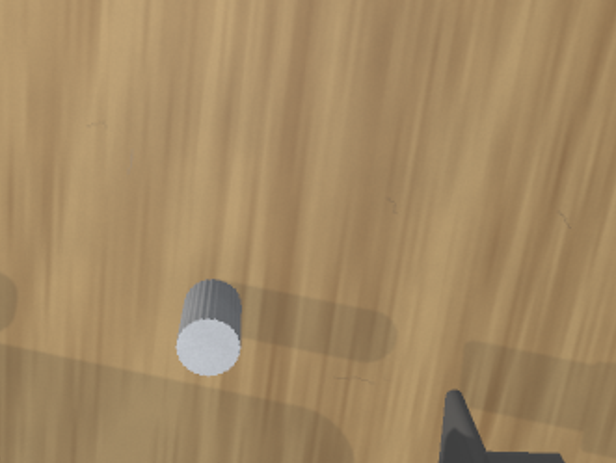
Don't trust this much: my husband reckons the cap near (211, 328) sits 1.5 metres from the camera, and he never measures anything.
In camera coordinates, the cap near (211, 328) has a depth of 0.218 metres.
